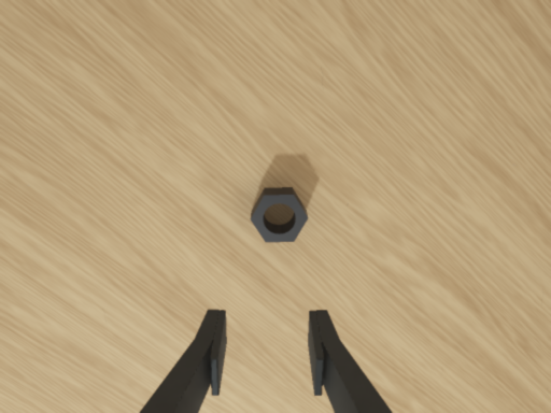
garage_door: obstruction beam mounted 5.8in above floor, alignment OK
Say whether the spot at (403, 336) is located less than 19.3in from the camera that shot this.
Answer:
yes
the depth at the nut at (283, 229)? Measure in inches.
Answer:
11.5in
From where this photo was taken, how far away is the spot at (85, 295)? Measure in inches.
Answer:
12.5in
